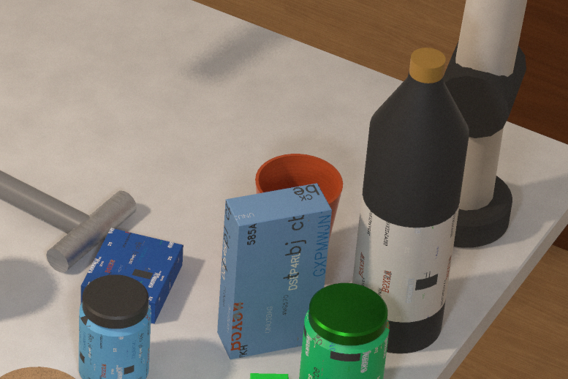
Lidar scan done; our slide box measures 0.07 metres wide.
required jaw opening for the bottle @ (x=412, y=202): 0.09 metres
